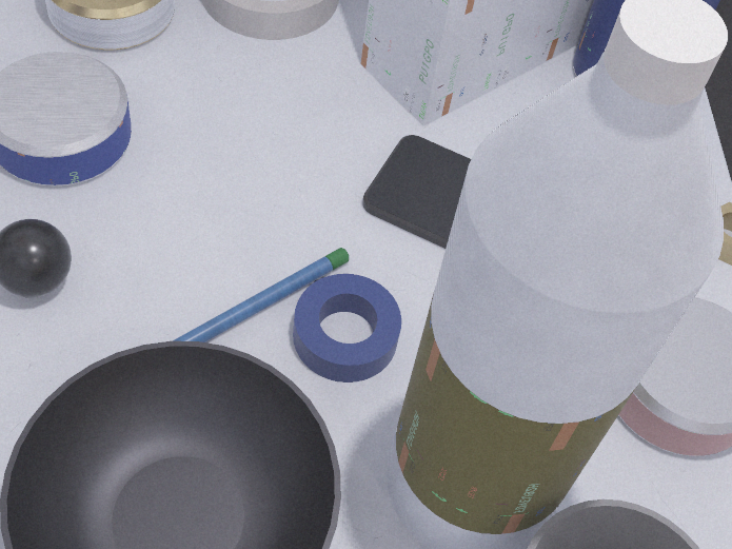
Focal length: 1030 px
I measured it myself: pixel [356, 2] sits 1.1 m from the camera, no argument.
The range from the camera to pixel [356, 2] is 1.1 m.
